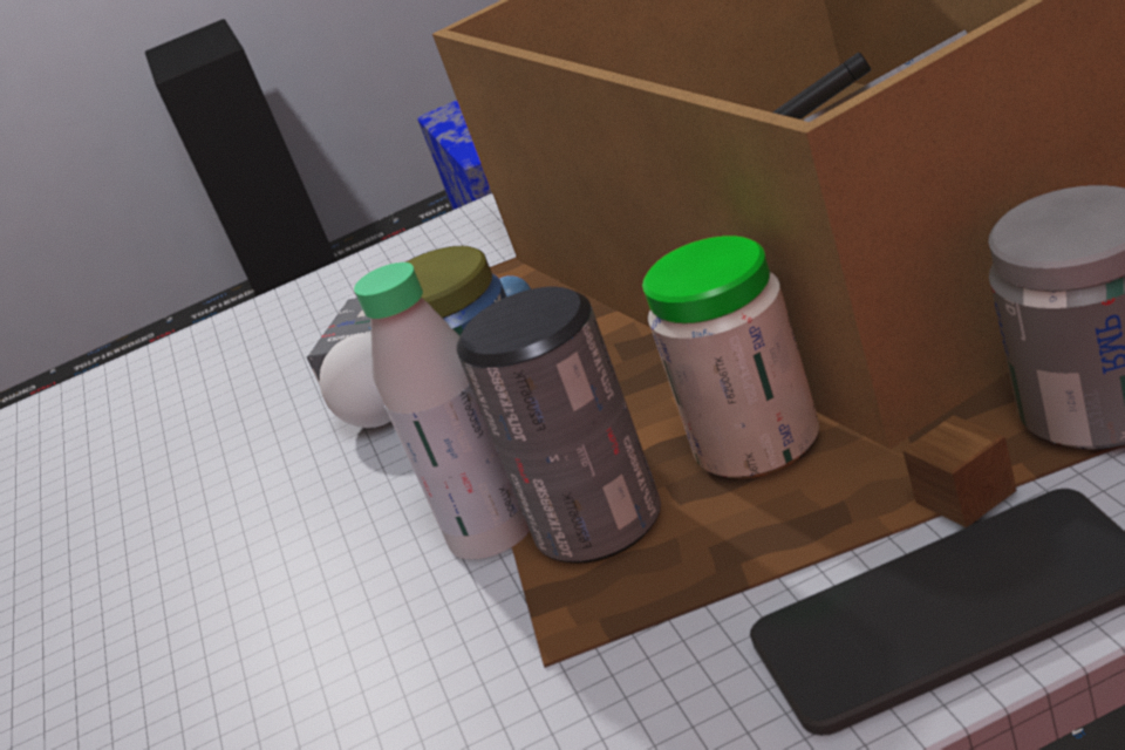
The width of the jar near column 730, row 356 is 0.063m.
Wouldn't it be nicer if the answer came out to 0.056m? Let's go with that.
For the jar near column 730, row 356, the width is 0.063m.
